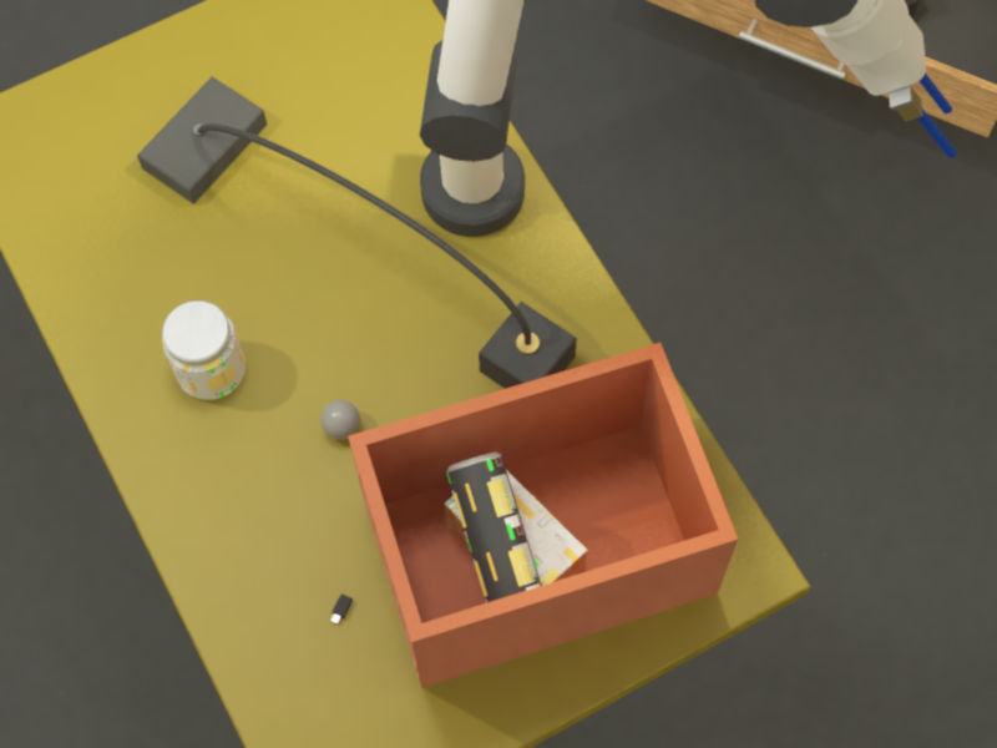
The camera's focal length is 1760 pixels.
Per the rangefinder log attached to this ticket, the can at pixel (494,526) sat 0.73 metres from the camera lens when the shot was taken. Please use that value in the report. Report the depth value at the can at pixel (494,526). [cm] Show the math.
Distance = 73.0 cm (from the question)
There's nothing to calculate: the depth is 73.0 cm.
